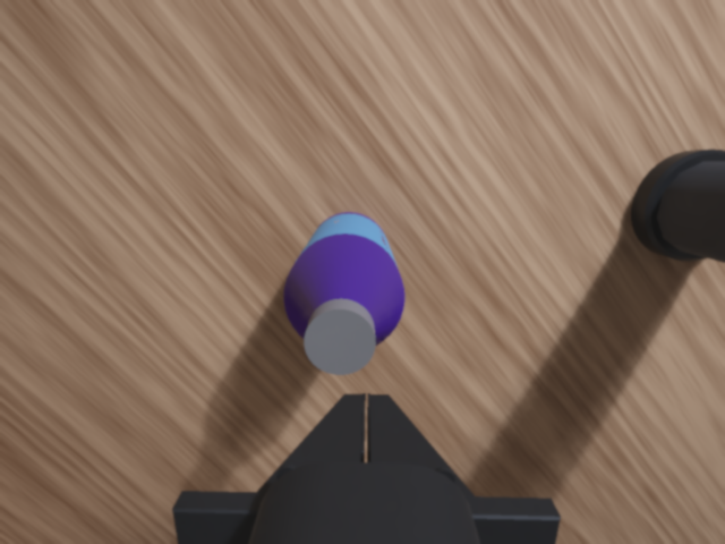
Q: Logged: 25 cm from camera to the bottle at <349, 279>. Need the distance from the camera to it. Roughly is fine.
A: The answer is 25 cm.
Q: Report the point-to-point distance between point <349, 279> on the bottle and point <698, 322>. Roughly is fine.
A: I get 48 cm.
